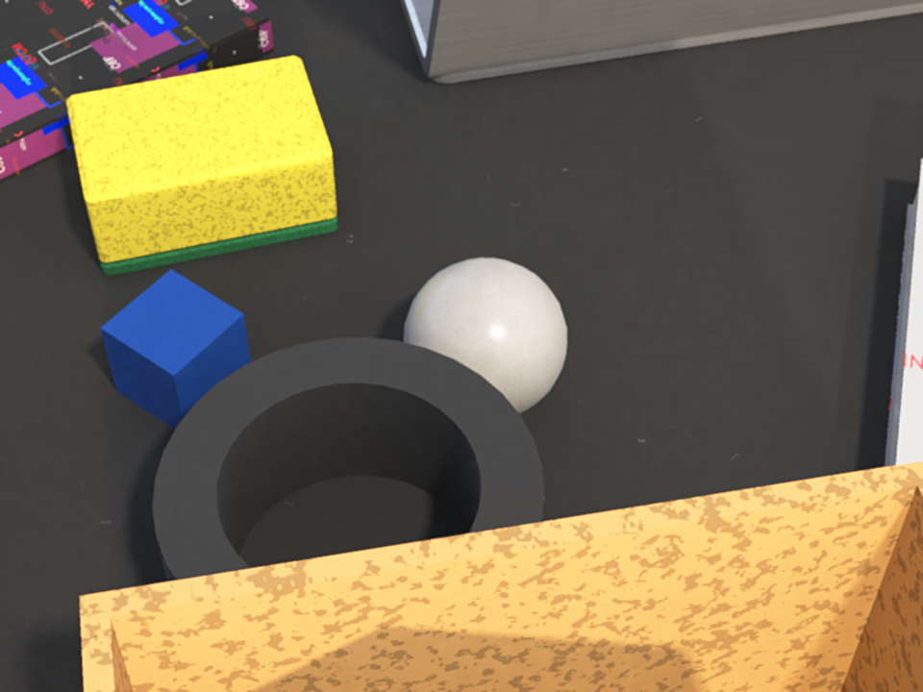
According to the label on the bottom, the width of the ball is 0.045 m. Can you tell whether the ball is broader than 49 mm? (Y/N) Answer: N.
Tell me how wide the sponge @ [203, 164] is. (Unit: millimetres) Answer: 76 mm.
